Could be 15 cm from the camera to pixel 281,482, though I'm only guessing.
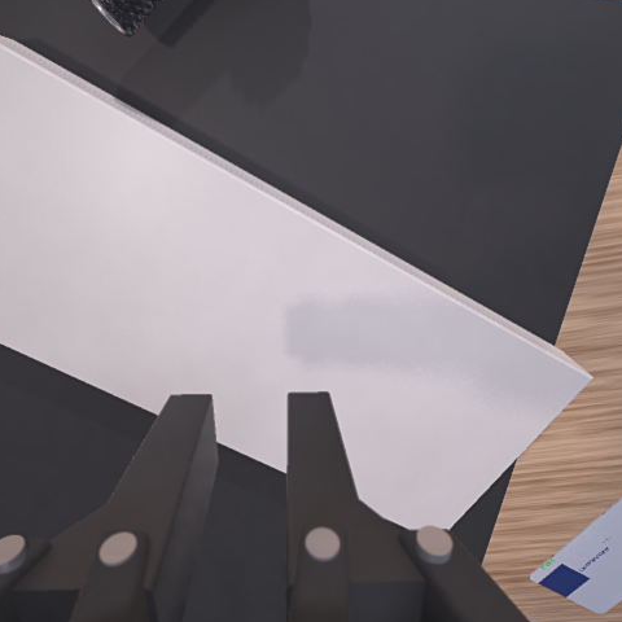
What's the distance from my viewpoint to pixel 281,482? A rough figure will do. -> 21 cm.
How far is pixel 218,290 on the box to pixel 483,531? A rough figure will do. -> 19 cm.
